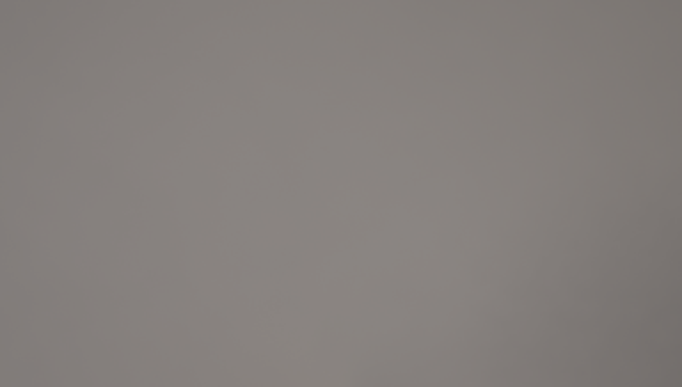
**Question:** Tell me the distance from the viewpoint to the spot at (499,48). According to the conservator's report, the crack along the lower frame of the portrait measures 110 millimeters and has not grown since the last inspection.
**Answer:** 192 millimeters

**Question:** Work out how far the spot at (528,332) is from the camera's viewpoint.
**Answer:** 189 millimeters

